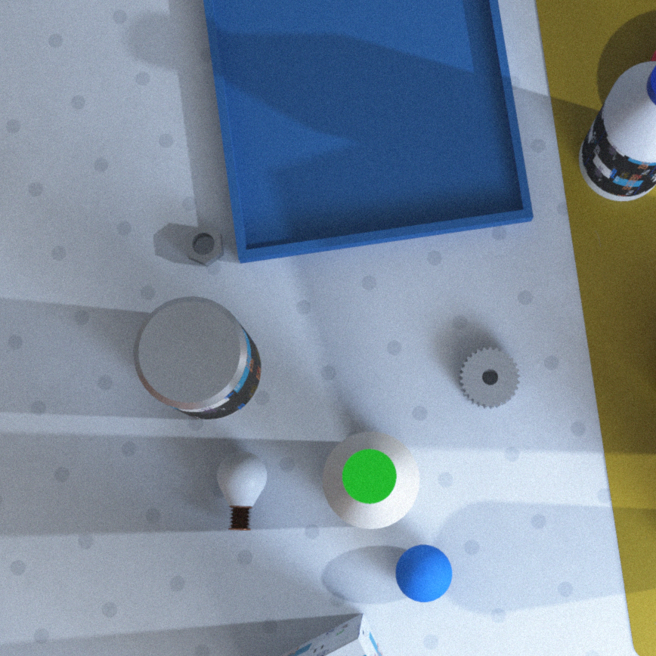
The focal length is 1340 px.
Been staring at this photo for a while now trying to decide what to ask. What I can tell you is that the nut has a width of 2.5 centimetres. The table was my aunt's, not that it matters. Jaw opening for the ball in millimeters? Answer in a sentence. In reality, the ball is 34 millimetres wide.
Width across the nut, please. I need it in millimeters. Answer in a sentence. The width across the nut works out to 25 millimetres.
